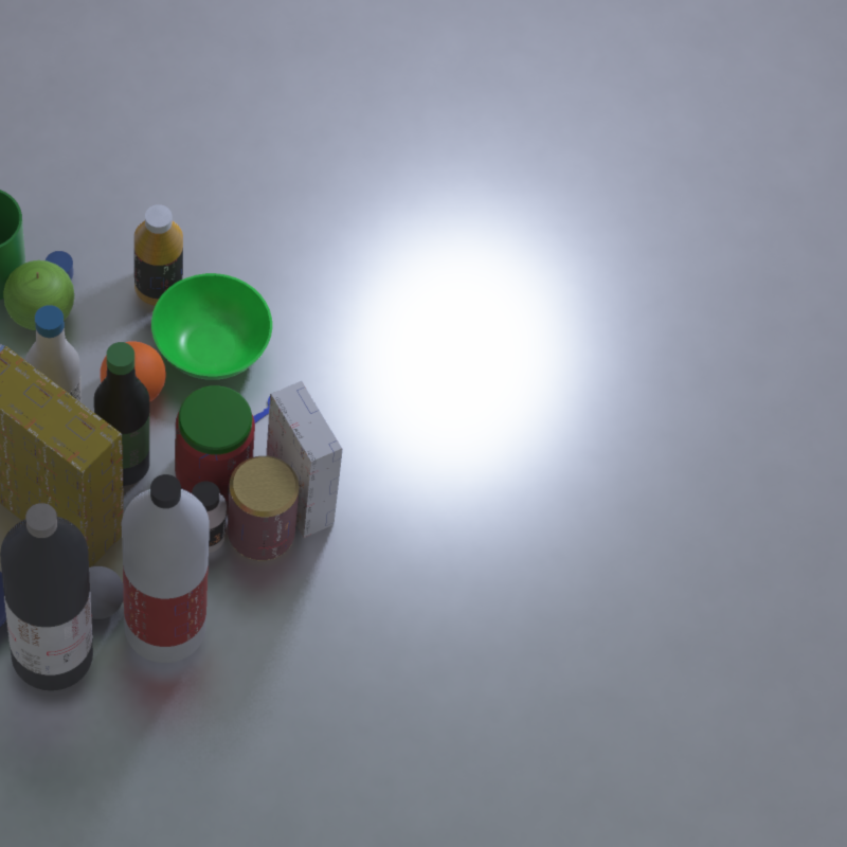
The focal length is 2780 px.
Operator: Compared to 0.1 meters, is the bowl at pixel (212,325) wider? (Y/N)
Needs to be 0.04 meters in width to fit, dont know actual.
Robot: Y.
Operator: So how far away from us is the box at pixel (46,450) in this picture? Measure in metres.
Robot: 2.85 meters.
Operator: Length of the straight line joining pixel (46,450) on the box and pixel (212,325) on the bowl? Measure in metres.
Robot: 0.39 meters.
